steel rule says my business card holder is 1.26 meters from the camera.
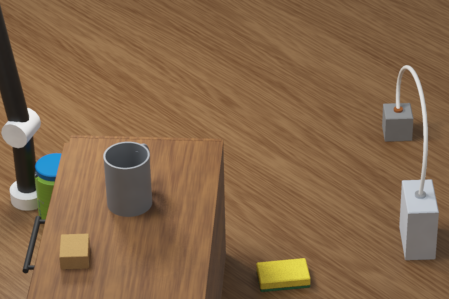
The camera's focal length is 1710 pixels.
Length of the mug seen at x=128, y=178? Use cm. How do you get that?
Distance from the camera ≈ 297.0 cm
Opposite edges: (126, 142), (129, 216)
Size in pixels = √((129 - 126)² + (216 - 142)²) = 74 px
Actual size = distance from the camera × size in pixels / focal length = 297.0 × 74 / 1710 = 12.9 cm
